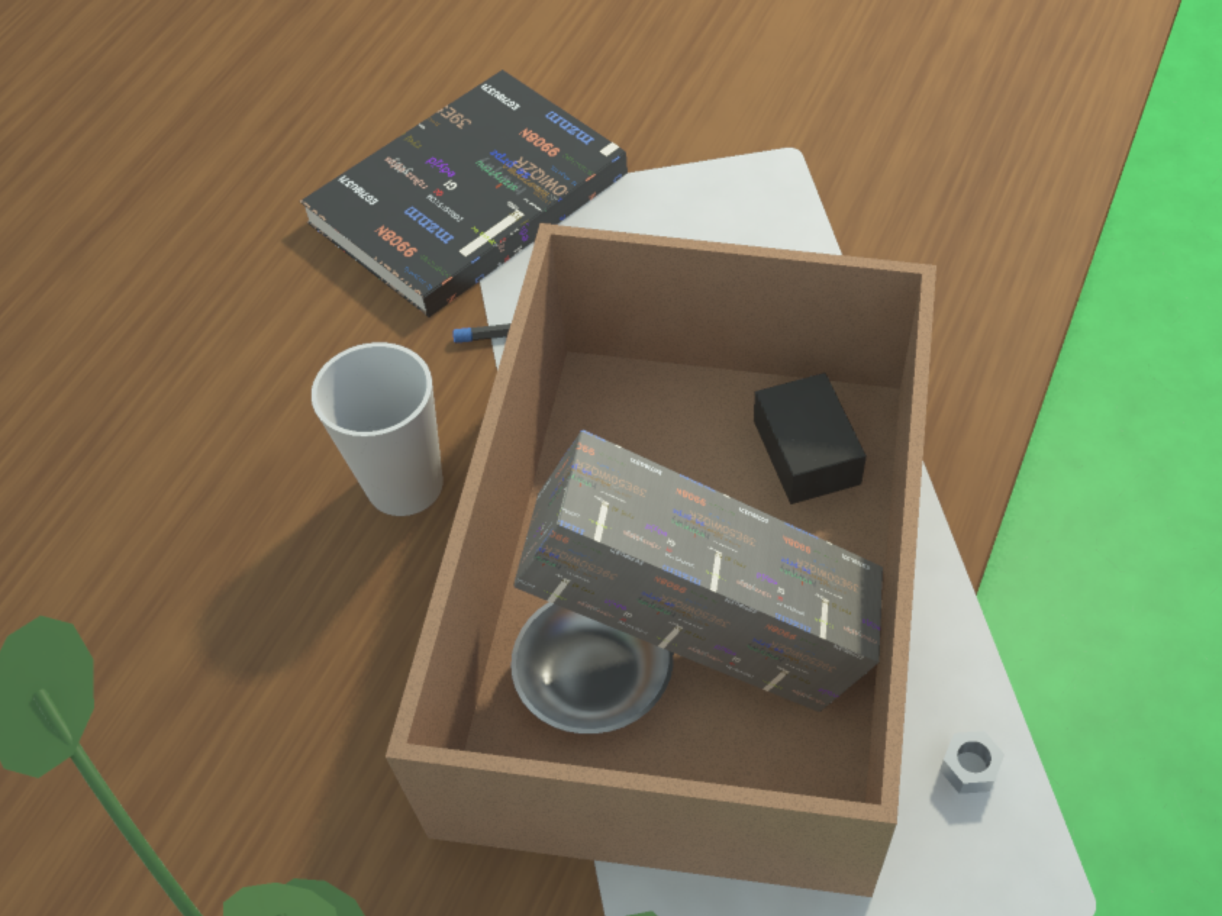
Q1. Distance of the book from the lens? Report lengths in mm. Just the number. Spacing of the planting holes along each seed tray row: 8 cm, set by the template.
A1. 1023

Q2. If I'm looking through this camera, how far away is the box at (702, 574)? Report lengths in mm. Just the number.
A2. 729

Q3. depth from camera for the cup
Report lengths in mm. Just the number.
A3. 873

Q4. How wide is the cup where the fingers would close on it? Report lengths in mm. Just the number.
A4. 67

